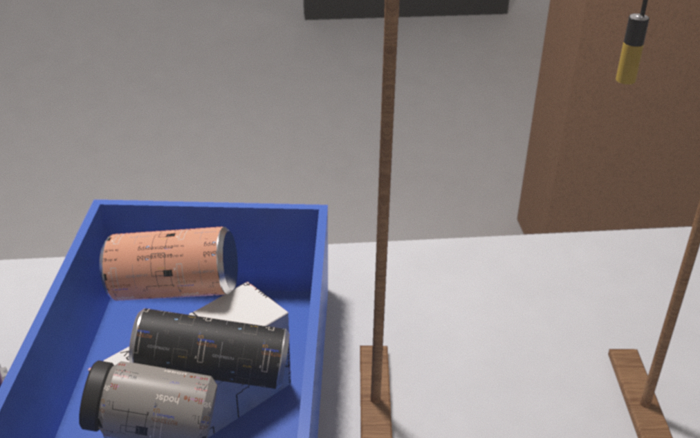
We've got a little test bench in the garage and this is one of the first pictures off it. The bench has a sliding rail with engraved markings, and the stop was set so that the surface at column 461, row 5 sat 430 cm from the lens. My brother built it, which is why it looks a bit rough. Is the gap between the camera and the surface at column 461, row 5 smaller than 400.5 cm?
No
